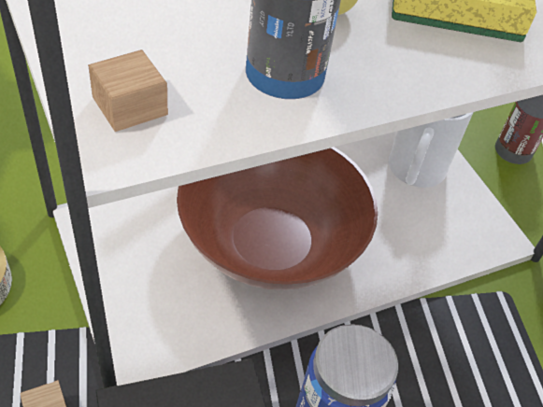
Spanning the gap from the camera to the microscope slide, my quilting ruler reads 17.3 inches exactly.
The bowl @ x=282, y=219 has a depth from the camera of 29.1 inches.
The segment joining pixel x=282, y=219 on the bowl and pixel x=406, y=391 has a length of 8.4 inches.
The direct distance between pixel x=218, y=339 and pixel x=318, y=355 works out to 6.8 inches.
